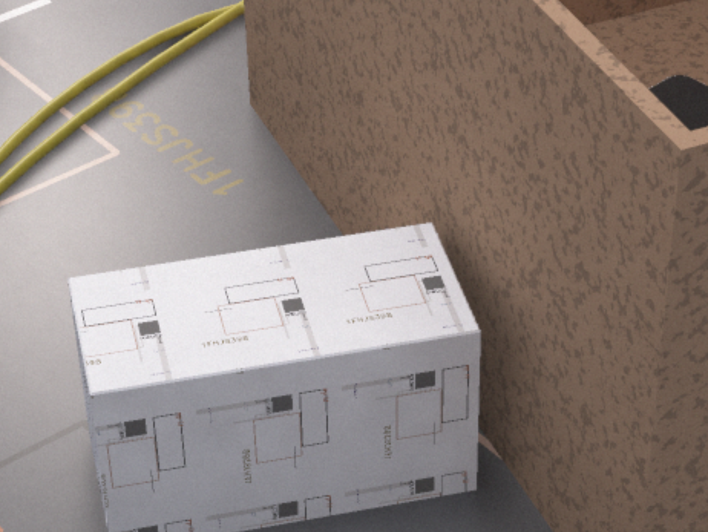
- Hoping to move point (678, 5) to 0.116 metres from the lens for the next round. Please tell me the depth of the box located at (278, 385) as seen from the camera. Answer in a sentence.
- The z-distance from the camera to the box located at (278, 385) is 0.746 metres.
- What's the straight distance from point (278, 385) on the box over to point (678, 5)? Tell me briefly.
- Point (278, 385) on the box and point (678, 5) are 0.447 metres apart.
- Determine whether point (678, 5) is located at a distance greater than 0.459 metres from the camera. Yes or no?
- Yes.
